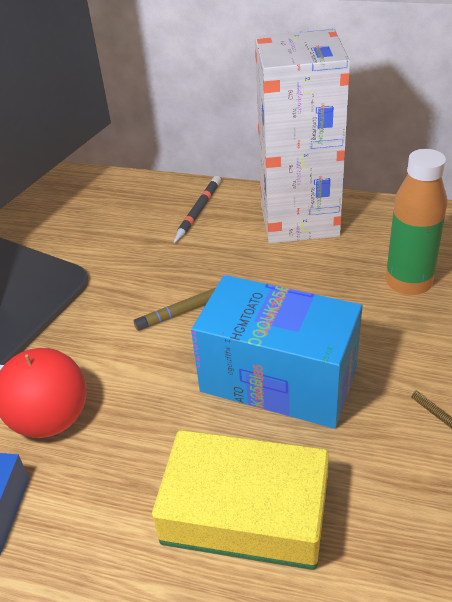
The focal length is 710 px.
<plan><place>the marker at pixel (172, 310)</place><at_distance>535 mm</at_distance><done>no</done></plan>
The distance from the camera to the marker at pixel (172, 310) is 665 mm.
